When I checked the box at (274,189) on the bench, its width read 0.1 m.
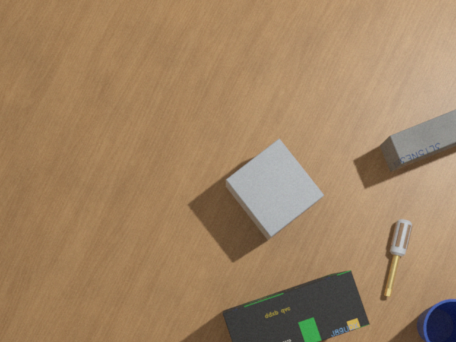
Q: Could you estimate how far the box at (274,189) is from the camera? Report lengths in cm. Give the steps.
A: Actual size ≈ 10.0 cm (your figure)
Edges: (245, 211), (302, 167)
Apparent size = √((302 − 245)² + (211 − 167)²) = 72 px
Focal length ≈ 1060 px
Depth = focal length × actual size ÷ apparent size = 1060 × 10.0 ÷ 72 = 147.2 cm
